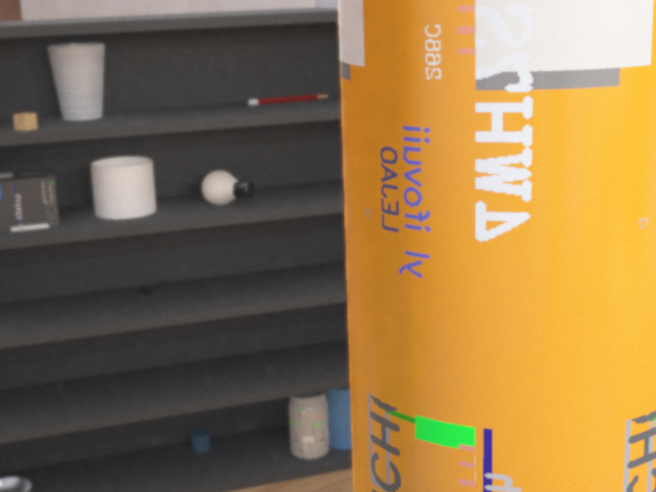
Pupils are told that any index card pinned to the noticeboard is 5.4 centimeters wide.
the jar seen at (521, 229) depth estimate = 18 centimeters
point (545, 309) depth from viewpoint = 18 centimeters
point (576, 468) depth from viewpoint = 19 centimeters
